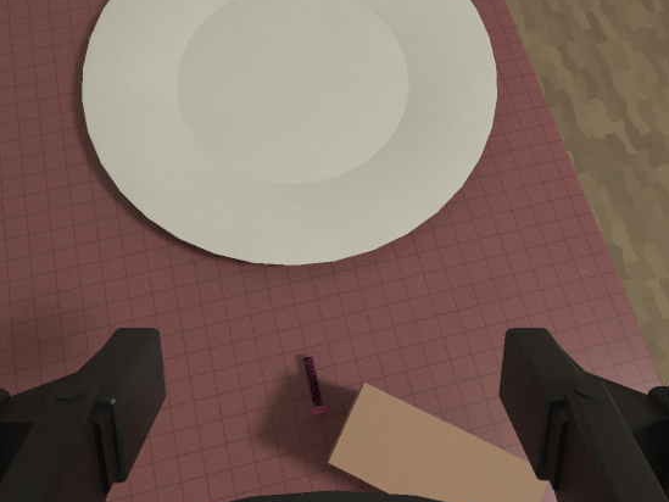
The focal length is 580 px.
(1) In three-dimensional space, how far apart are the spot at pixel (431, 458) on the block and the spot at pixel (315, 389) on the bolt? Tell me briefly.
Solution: 8.1 cm or so.
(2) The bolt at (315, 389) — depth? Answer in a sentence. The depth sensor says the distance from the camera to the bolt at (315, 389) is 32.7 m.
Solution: That 32.7 m doesn't fit this picture. I'd estimate 32.7 cm.
